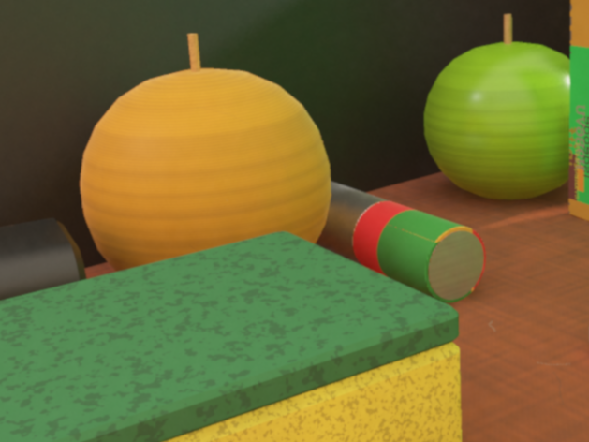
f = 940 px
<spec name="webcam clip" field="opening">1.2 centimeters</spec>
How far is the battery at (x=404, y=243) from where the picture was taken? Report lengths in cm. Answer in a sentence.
The depth is 25.5 centimeters.
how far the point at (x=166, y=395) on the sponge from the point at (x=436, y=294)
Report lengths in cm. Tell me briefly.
Around 12 centimeters.
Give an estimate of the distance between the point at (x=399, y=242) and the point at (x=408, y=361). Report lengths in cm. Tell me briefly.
Roughly 9.3 centimeters.
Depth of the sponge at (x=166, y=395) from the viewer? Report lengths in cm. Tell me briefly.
14.6 centimeters.
